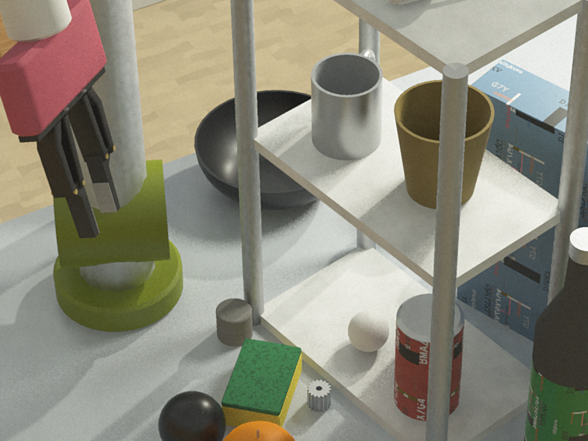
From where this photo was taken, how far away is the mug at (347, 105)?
Maybe 1.82 m.
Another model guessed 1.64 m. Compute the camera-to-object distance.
That's 1.82 m.
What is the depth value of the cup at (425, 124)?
1.82 m, roughly.
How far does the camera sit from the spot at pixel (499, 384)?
1.97 m or so.
